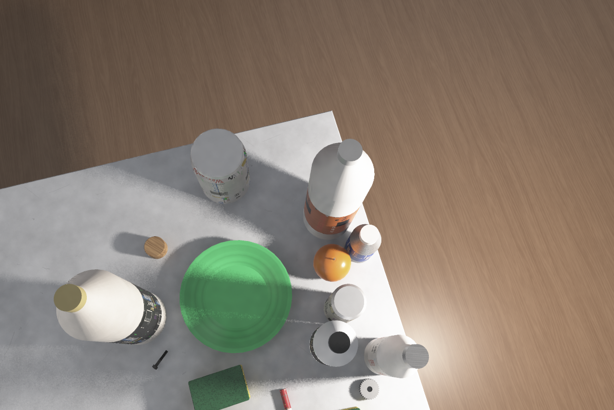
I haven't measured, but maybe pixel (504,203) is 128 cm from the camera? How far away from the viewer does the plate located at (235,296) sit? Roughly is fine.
Relative to the camera, the plate located at (235,296) sits at a depth of 87 cm.

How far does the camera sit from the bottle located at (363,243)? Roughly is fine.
The z-distance from the camera to the bottle located at (363,243) is 81 cm.

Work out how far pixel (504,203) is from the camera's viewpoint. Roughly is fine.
Seen from the camera, pixel (504,203) lies at a depth of 163 cm.

